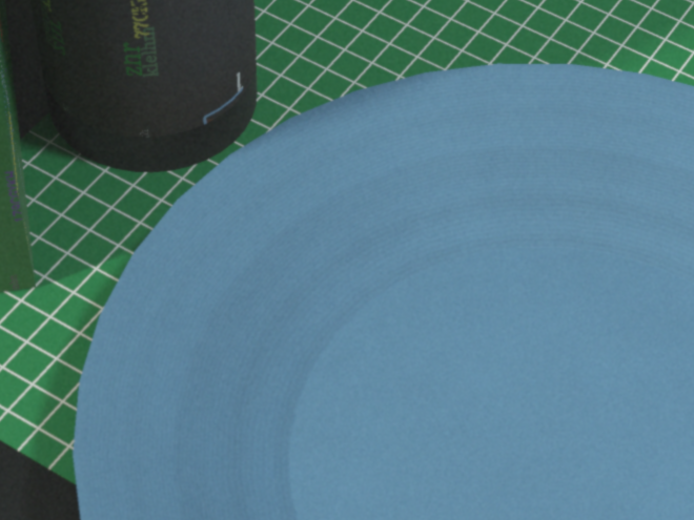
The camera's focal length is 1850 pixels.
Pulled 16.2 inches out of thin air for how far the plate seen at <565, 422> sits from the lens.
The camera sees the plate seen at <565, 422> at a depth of 18.5 inches.
